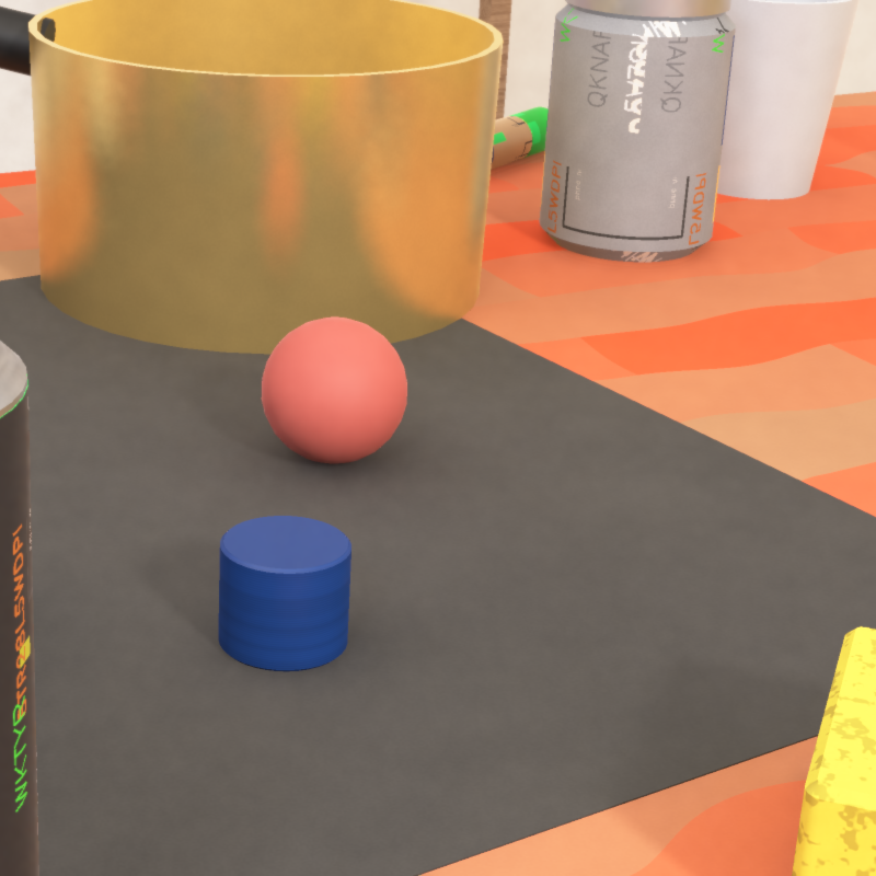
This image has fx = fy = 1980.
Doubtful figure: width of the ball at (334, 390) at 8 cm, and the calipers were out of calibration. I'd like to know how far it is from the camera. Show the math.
True span ≈ 4.1 cm
Endpoints: (262, 390), (406, 390)
Span in the image = 406 - 262 = 144 px
Distance from the camera = focal length × true span / span in the image = 1980 × 4.1 / 144 = 56.4 cm
